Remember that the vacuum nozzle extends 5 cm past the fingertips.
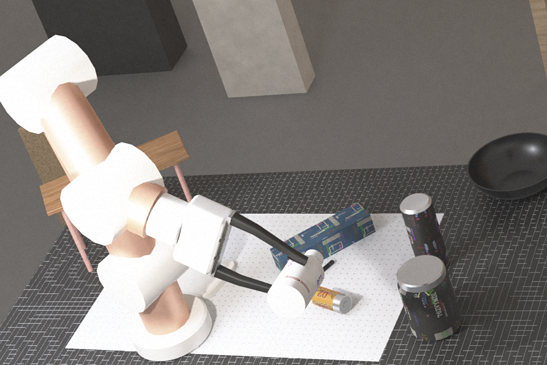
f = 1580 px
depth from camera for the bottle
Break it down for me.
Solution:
Physical size ~ 5.8 cm
Edges: (281, 271), (314, 294)
Size in pixels = sqrt((314 - 281)**2 + (294 - 271)**2) = 40 px
Depth = focal length * physical size / size in pixels = 1580 * 5.8 / 40 = 229.1 cm
